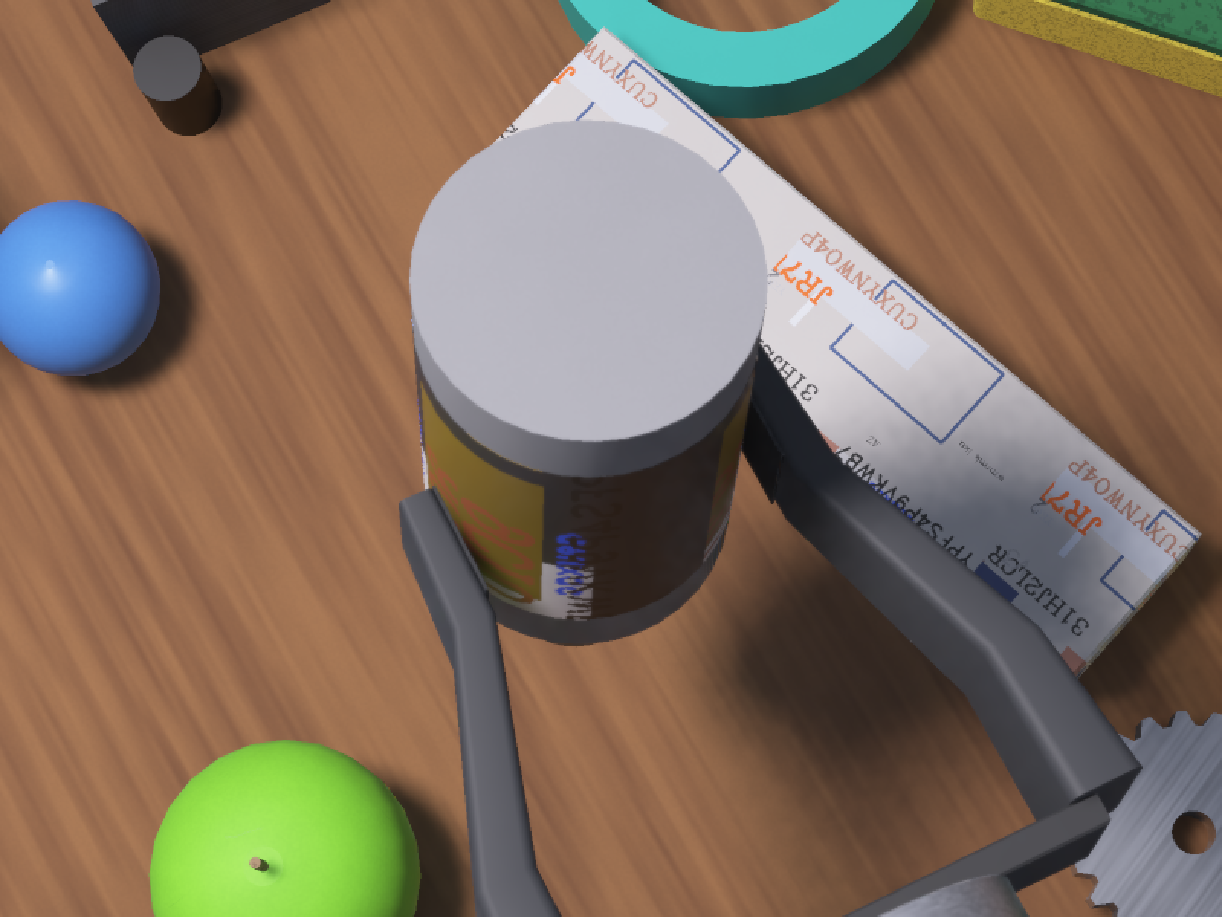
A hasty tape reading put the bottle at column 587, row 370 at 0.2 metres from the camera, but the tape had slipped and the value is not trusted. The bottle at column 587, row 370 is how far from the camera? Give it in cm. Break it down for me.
Actual span: about 5.8 cm
Edge pixels: (418, 392), (753, 372)
Span in pixels = sqrt((753 - 418)^2 + (392 - 372)^2) = 336 px
Focal length: about 2980 px
Depth = focal length * actual span / span in pixels = 2980 * 5.8 / 336 = 51.4 cm
